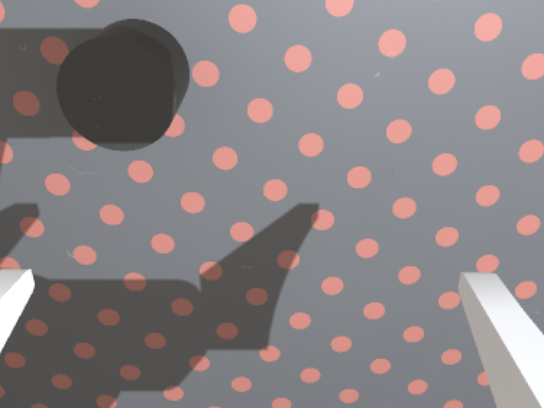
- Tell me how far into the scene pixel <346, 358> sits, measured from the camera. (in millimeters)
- 257 millimetres.
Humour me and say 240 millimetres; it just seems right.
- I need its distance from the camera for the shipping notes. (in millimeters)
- Somewhere near 257 millimetres.
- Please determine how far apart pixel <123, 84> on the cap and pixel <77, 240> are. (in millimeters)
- Roughly 87 millimetres.
